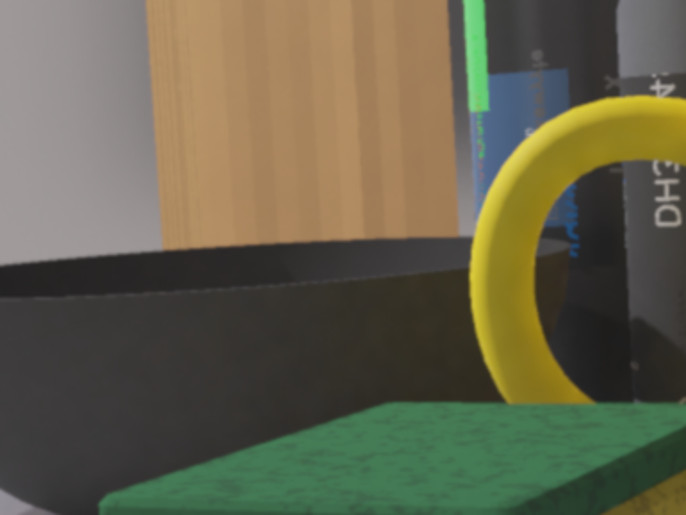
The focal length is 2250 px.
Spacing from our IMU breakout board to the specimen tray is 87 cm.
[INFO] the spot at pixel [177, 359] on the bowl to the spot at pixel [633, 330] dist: 12.1 cm
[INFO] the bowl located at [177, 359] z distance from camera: 38.6 cm
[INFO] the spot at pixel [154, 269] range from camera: 52.1 cm
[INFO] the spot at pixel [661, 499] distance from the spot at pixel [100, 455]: 13.5 cm
